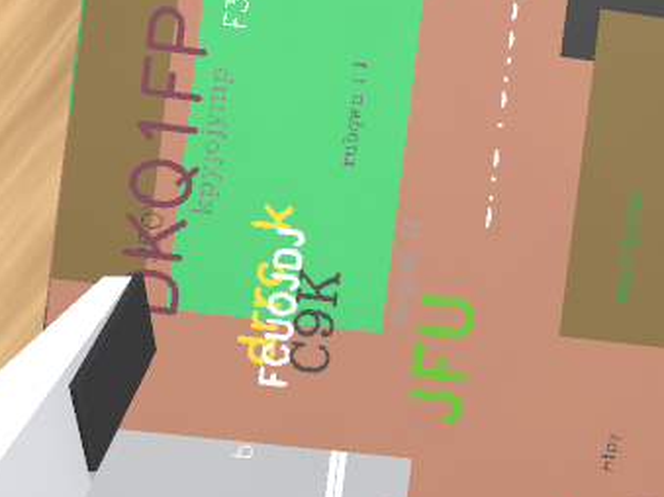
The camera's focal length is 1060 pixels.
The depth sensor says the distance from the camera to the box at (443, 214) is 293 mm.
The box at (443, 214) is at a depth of 293 mm.
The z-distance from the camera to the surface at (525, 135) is 291 mm.
